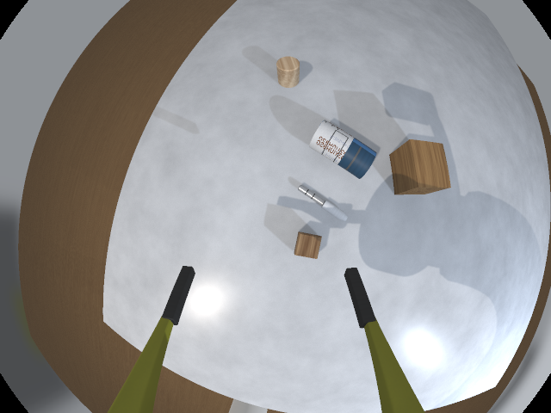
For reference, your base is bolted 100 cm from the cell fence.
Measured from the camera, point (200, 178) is 21.2 cm away.
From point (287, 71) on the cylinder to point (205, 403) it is 200 cm.
